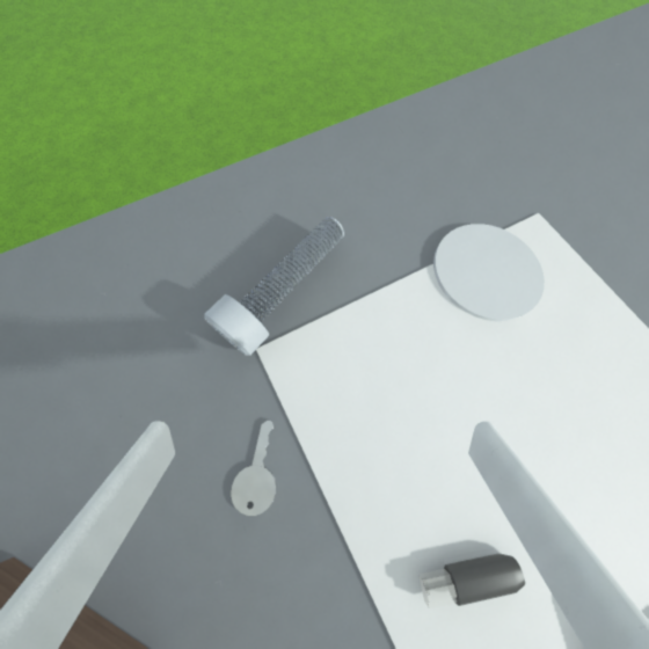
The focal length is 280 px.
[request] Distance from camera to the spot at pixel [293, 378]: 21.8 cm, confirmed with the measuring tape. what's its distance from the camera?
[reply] 21.8 cm
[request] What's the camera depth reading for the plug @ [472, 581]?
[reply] about 16.7 cm
